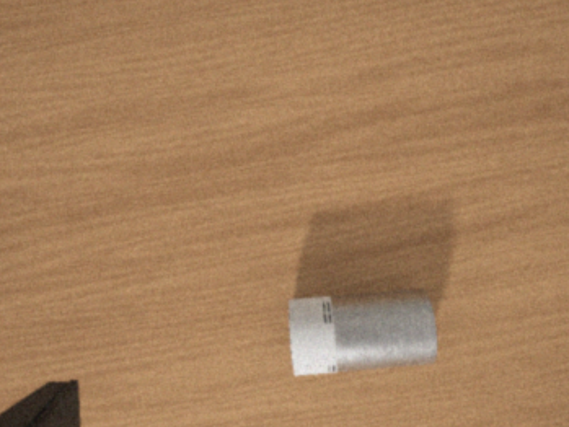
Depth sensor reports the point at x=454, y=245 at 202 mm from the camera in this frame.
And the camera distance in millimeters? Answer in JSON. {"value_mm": 202}
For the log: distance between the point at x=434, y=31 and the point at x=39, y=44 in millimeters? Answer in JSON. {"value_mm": 159}
